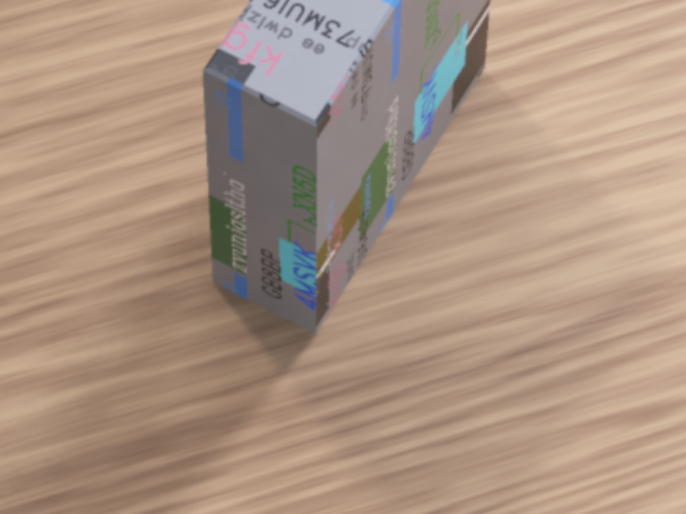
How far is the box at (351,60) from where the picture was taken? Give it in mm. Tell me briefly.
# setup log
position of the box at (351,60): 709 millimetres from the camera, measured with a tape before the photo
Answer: The stated value is 709 millimetres.
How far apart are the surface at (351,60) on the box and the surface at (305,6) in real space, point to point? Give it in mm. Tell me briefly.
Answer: I get 14 millimetres.
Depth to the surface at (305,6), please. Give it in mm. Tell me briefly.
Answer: It's 714 millimetres away.
